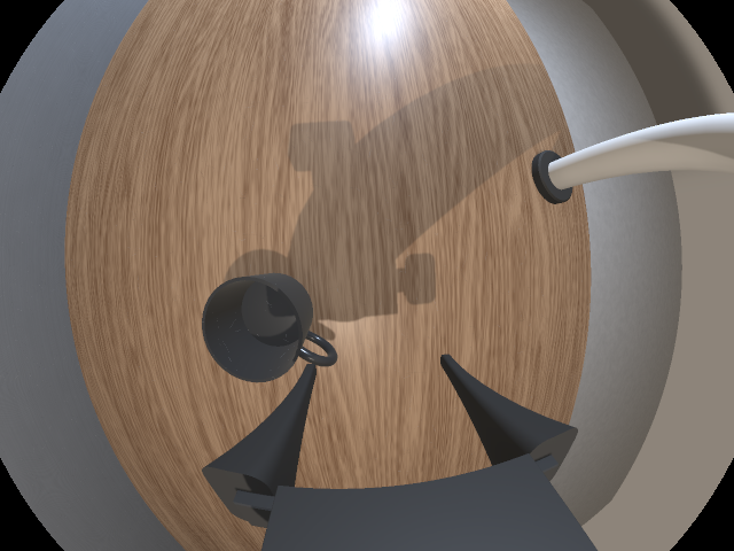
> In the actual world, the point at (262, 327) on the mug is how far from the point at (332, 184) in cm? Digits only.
18.9
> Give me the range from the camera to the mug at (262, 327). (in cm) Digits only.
28.1
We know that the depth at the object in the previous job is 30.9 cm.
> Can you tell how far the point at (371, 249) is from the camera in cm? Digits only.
29.7
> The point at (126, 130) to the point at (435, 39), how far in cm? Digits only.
54.9
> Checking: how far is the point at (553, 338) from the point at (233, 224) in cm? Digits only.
50.7
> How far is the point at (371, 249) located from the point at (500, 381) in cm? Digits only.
27.8
